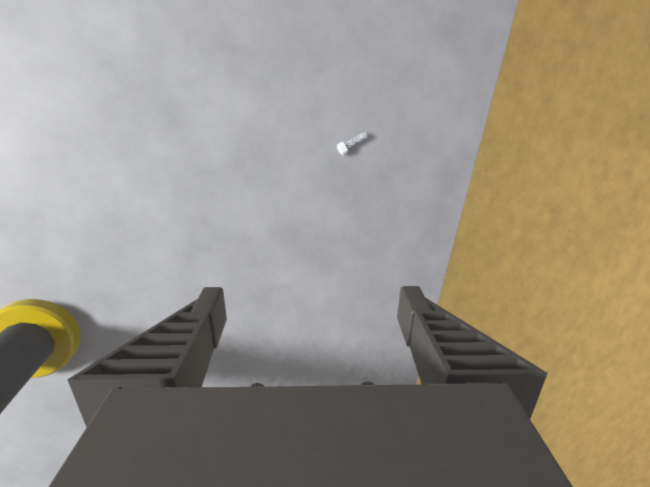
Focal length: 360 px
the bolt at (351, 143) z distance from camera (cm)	42.8
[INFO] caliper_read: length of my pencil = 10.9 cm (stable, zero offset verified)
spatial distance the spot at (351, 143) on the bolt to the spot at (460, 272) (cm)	115.1
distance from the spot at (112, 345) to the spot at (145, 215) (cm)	16.8
